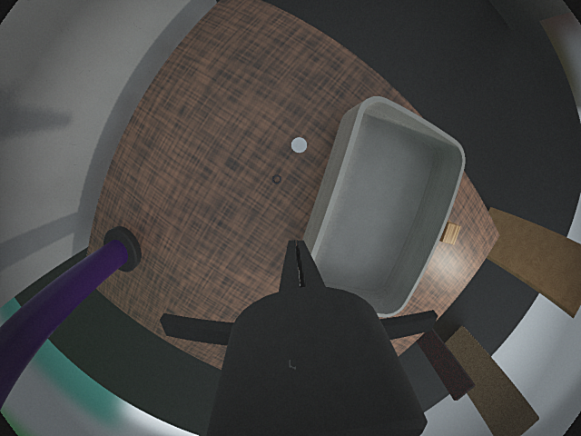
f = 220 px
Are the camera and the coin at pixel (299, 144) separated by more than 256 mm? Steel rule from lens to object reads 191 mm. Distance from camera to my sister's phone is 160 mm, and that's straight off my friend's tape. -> nope
